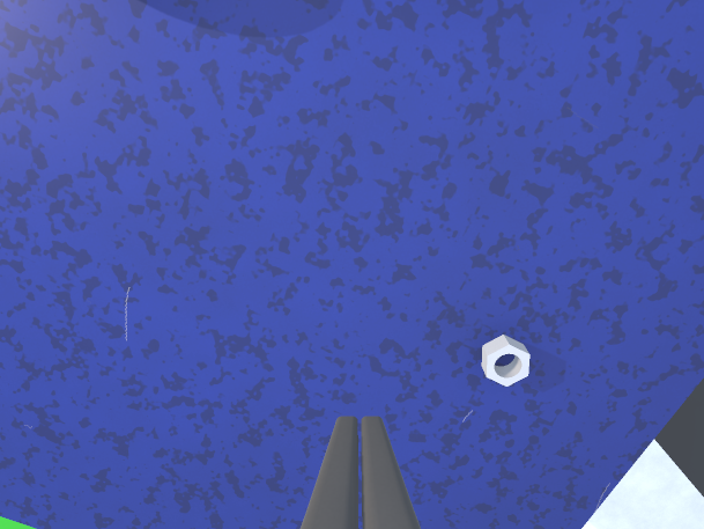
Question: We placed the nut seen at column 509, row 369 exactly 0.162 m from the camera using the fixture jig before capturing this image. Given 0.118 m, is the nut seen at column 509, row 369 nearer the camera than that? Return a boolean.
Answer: false

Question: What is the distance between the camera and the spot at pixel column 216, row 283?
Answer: 0.158 m

